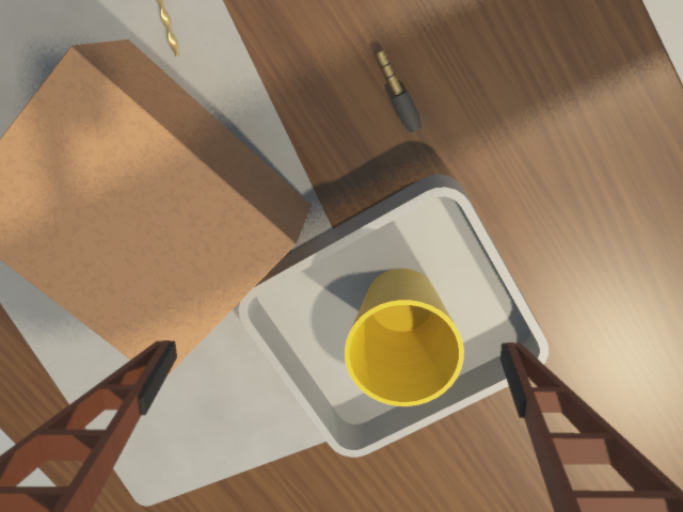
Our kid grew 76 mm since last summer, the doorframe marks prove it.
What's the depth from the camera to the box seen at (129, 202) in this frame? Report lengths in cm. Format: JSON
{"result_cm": 38.7}
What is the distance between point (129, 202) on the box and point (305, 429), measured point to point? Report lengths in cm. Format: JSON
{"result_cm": 24}
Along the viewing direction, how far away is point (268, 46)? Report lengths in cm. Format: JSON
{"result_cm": 43.5}
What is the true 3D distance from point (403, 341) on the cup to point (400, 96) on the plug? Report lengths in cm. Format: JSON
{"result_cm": 17.1}
